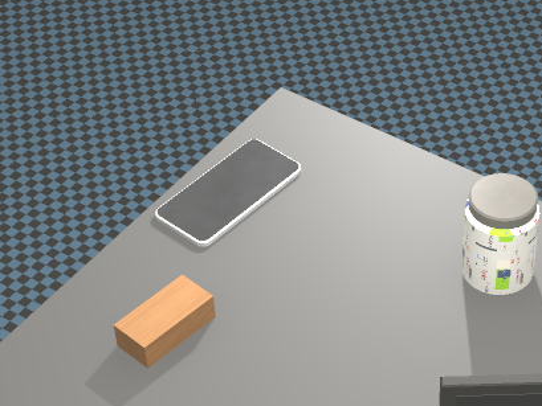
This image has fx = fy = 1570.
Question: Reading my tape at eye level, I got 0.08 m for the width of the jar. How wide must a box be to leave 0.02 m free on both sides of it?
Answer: 0.12 m

